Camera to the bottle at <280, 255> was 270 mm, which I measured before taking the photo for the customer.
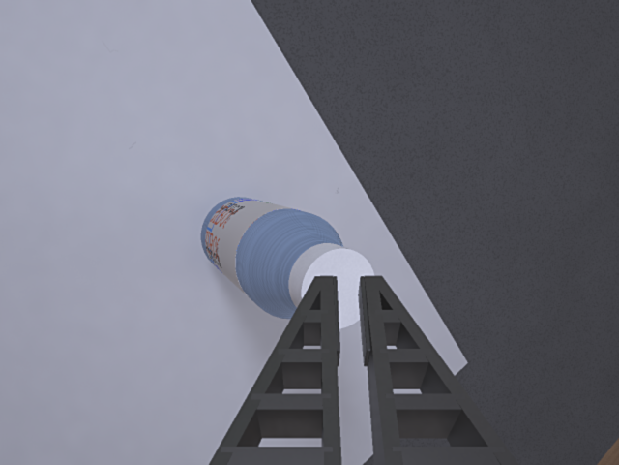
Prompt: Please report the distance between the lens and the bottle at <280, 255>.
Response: 270 mm

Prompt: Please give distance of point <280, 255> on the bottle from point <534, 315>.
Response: 417 mm

